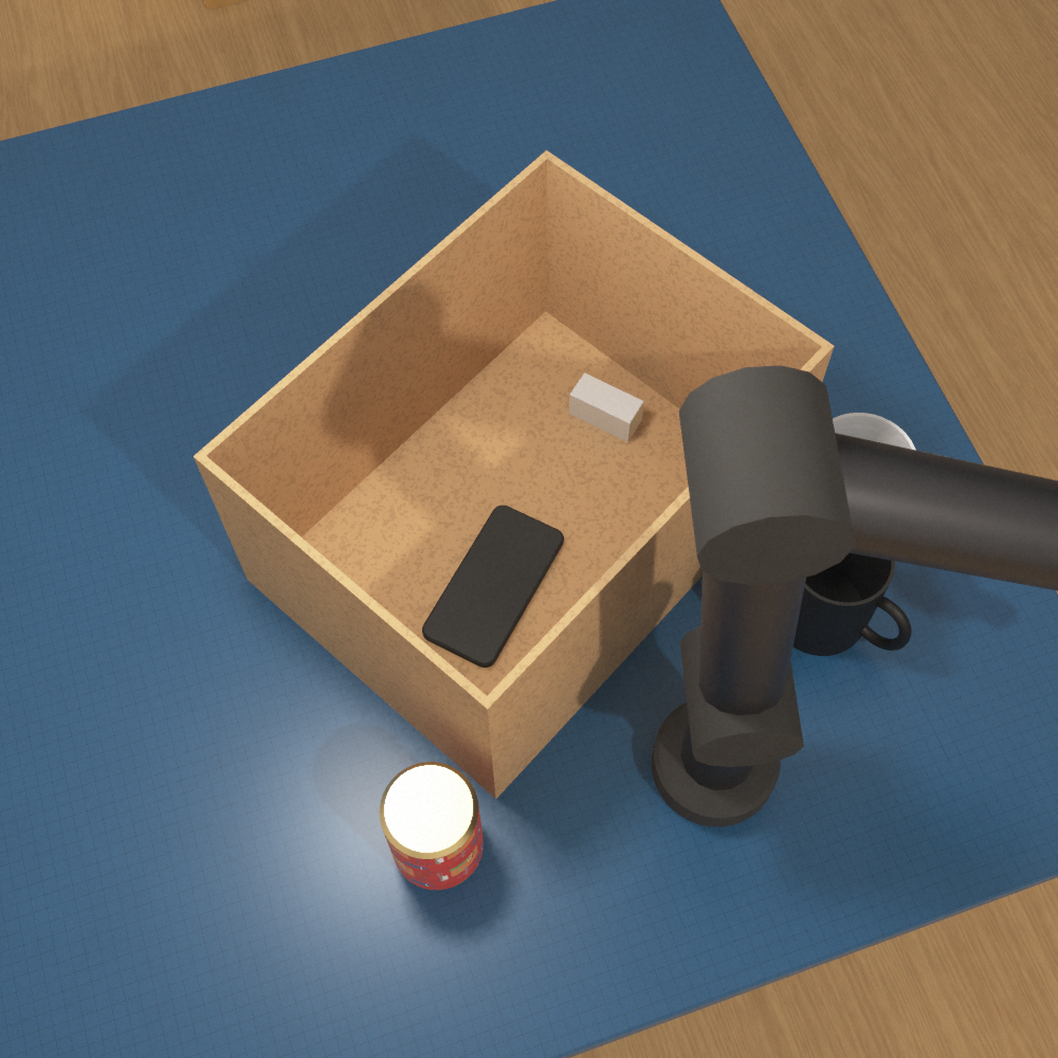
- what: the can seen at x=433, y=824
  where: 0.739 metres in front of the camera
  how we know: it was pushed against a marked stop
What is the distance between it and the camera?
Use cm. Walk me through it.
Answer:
Distance ≈ 73.9 cm (given)
So the depth is 73.9 cm.
